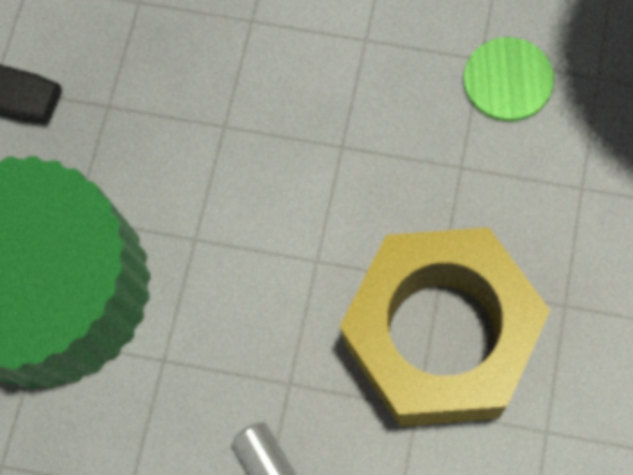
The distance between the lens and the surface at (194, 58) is 26.6 centimeters.
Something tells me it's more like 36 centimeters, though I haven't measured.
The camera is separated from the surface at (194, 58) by 26.6 centimeters.
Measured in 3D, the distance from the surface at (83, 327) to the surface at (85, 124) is 6.2 centimeters.
